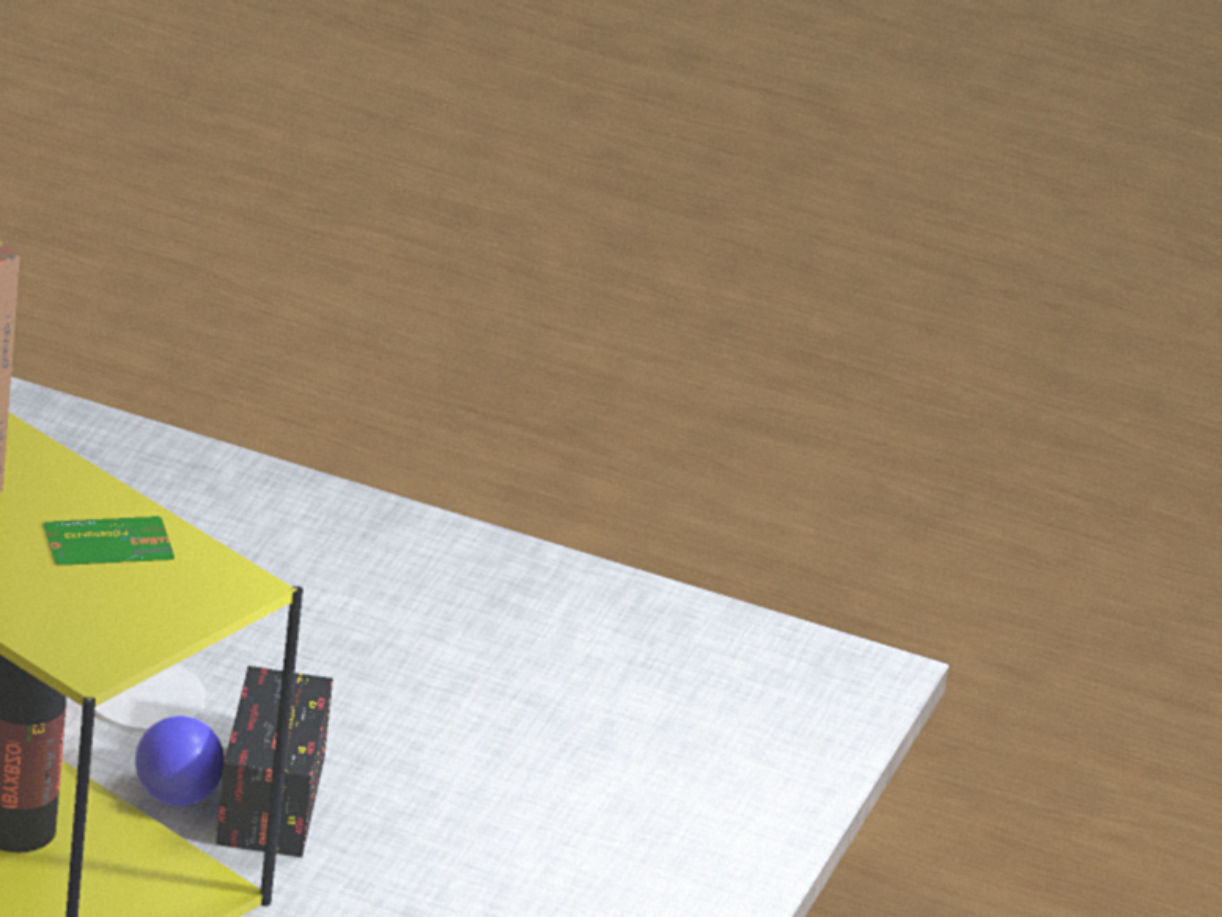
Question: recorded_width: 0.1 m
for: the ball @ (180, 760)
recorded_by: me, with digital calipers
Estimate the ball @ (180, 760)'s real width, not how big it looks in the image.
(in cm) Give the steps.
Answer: Physical size = 10.0 cm, as given
Answer: 10.0 cm
